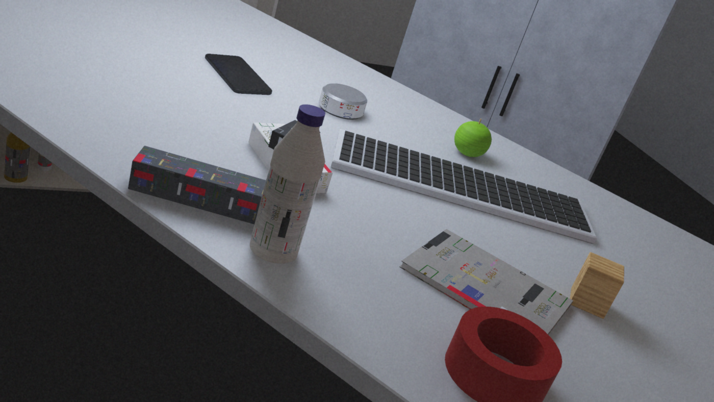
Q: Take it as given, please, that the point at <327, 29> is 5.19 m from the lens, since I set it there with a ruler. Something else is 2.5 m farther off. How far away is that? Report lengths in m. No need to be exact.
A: 7.69 m.
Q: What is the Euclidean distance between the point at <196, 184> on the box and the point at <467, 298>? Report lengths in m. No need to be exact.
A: 0.46 m.
